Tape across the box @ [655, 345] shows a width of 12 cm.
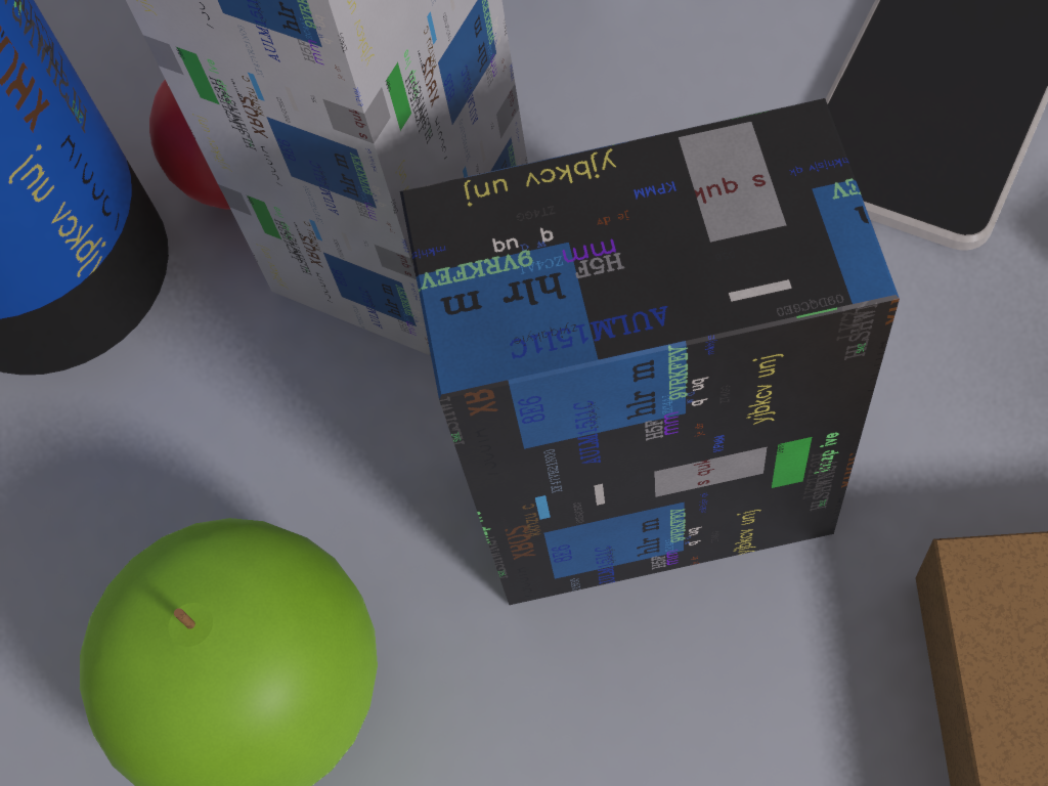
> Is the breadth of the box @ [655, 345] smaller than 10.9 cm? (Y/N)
N
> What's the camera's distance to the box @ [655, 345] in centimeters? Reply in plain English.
The camera is separated from the box @ [655, 345] by 36.1 cm.
